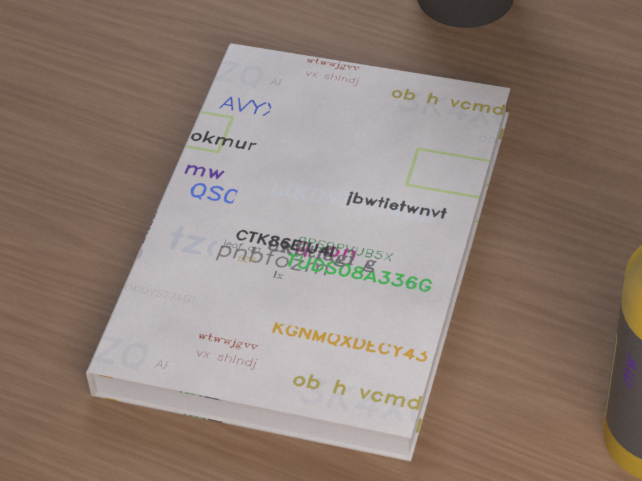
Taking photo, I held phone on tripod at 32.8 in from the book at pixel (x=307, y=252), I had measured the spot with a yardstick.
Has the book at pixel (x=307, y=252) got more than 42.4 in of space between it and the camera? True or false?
false
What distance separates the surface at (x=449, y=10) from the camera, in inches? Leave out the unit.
37.3
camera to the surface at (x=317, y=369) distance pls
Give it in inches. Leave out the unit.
31
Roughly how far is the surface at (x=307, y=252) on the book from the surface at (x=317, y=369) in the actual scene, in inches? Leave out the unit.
2.7
